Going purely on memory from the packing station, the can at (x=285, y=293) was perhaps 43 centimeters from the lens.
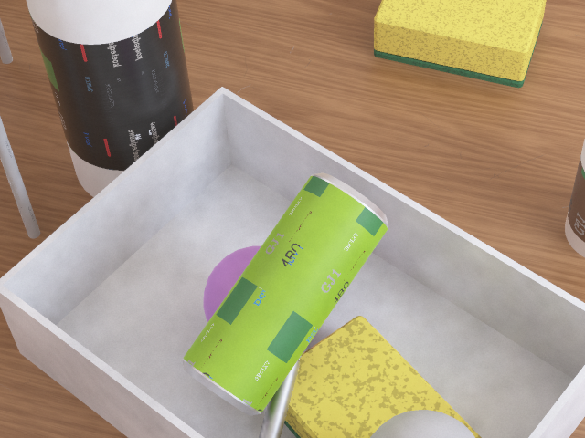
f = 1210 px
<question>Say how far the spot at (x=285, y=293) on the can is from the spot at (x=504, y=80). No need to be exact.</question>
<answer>31 centimeters</answer>
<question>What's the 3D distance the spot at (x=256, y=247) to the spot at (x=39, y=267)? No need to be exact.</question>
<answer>13 centimeters</answer>
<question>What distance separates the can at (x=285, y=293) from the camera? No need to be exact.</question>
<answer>65 centimeters</answer>
